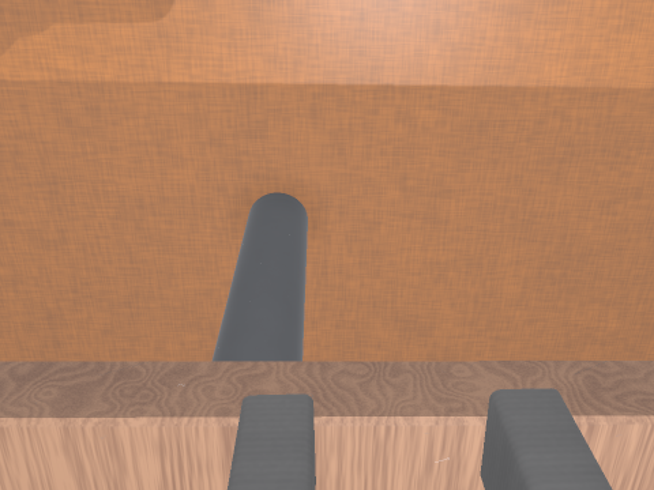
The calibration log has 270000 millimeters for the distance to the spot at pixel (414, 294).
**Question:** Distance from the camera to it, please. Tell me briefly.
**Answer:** Roughly 989 millimeters. The 270000 millimeters figure must have the wrong number or unit.

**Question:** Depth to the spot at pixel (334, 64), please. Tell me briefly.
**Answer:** It's about 820 millimeters away.

